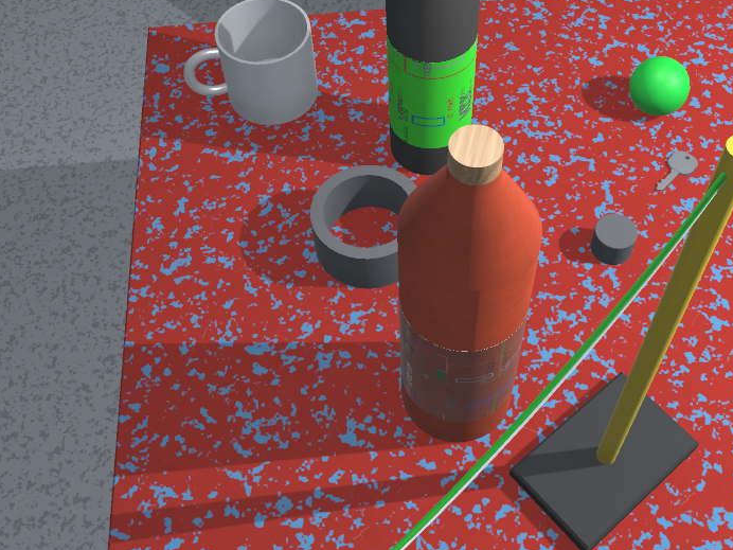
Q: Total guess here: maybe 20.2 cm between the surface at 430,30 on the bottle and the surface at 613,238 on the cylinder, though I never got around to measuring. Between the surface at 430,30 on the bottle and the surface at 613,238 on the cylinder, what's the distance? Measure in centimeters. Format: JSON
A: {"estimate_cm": 24.2}
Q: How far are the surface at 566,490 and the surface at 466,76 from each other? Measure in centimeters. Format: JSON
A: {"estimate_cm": 34.1}
